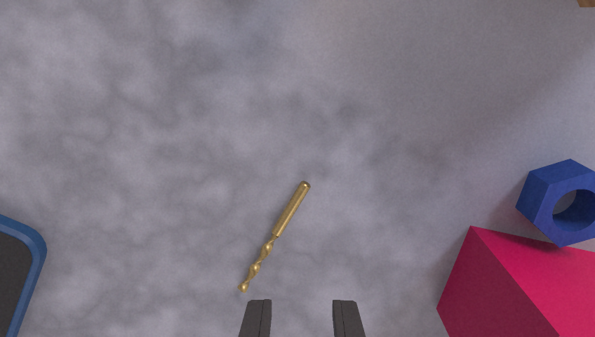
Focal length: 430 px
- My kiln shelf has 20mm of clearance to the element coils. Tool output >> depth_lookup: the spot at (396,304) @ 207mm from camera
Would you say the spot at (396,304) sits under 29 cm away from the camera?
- yes
